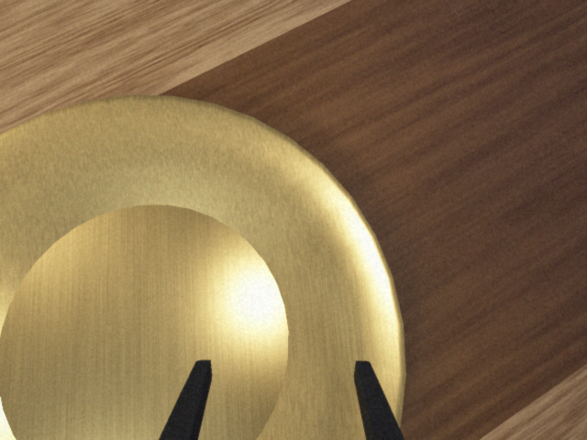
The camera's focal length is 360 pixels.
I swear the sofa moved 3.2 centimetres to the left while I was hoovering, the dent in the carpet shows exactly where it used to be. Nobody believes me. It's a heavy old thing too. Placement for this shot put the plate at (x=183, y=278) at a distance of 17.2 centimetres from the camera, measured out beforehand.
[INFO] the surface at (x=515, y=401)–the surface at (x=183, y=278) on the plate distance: 16.7 centimetres.
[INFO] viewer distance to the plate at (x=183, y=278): 17.2 centimetres.
